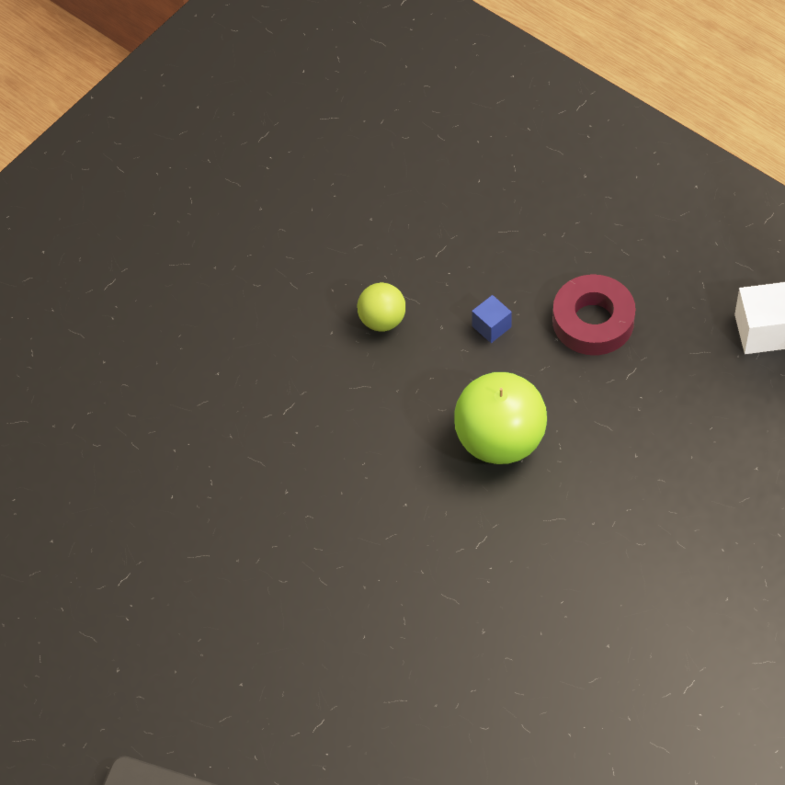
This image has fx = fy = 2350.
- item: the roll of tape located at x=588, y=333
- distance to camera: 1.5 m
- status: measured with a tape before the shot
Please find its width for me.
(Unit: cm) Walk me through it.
Distance ≈ 150.0 cm, as given
Endpoints: (552, 315), (634, 315)
Size in pixels = 634 − 552 = 82 px
Physical size = distance × size in pixels / focal length = 150.0 × 82 / 2350 = 5.2 cm
